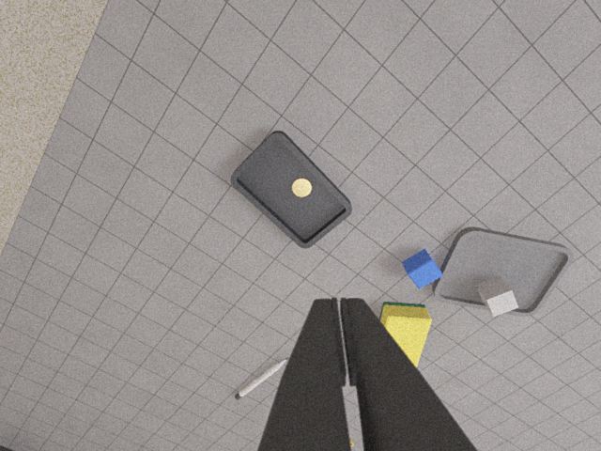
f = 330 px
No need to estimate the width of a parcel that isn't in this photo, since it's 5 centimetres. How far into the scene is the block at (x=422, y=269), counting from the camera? The distance between the lens and the block at (x=422, y=269) is 39 centimetres.
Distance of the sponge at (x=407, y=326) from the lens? The range from the camera to the sponge at (x=407, y=326) is 43 centimetres.
